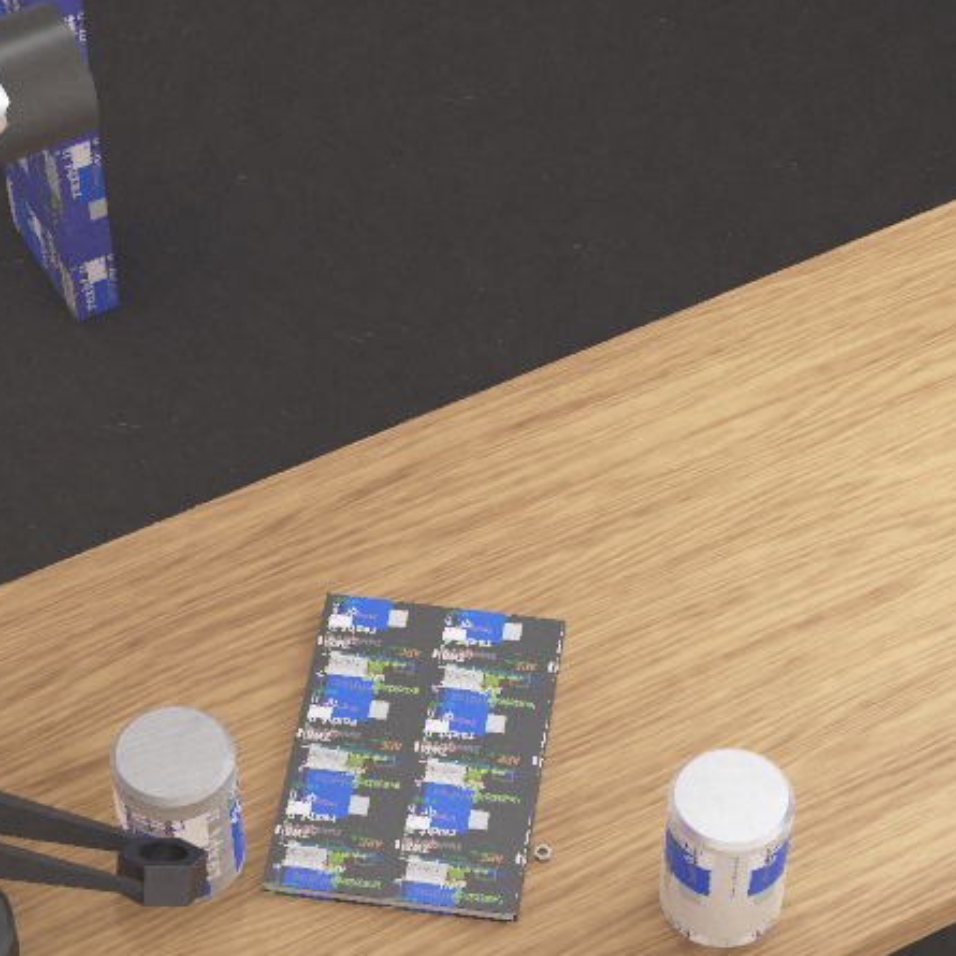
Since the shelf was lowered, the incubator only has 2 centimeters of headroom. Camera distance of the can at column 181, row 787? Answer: 186 centimeters
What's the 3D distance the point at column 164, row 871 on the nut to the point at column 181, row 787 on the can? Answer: 32 centimeters
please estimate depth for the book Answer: 199 centimeters
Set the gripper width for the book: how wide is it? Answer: 16 centimeters
